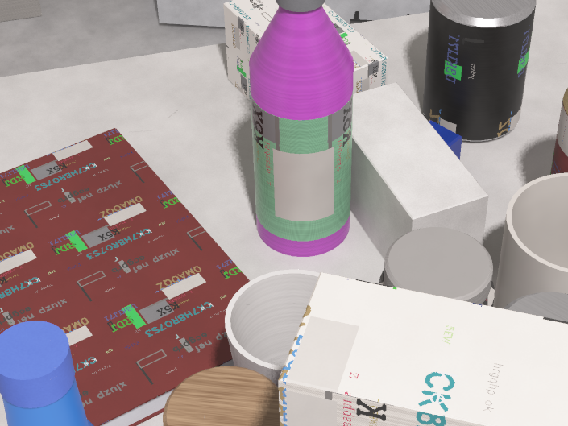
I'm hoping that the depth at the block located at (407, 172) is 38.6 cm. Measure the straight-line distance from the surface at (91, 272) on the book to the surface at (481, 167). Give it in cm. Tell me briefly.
29.4 cm or so.
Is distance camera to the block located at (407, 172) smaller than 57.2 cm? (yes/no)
no
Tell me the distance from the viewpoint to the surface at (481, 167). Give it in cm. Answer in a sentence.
Its depth is about 90.6 cm.
